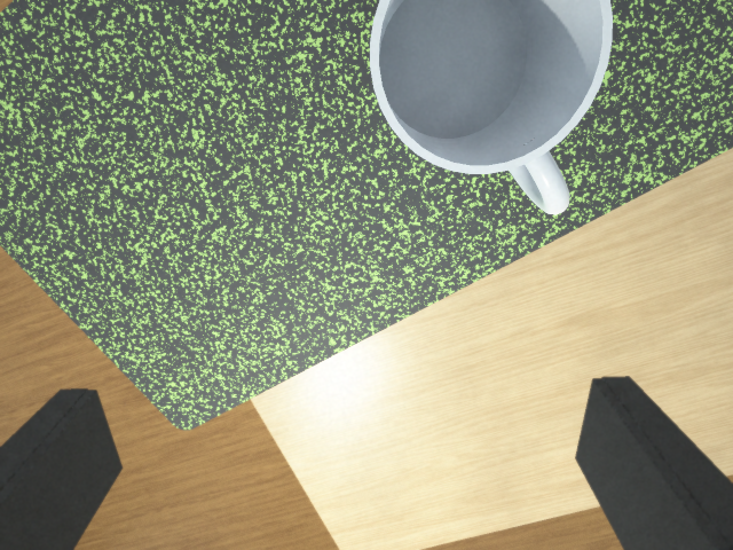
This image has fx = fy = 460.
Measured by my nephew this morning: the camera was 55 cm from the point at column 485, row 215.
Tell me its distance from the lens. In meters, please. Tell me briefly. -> 0.55 m from the camera.
